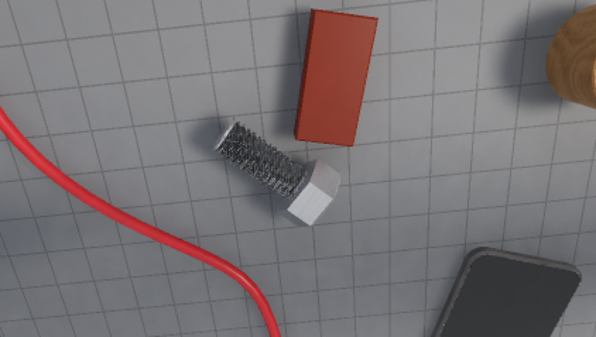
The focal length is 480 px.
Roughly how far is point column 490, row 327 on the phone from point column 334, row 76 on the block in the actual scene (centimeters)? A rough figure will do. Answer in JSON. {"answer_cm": 19}
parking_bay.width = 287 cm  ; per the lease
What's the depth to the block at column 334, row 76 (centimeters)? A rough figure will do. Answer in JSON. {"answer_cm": 24}
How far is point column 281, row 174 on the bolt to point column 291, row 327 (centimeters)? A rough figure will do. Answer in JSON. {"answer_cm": 11}
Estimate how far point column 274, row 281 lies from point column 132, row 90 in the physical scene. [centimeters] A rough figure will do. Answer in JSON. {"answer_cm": 13}
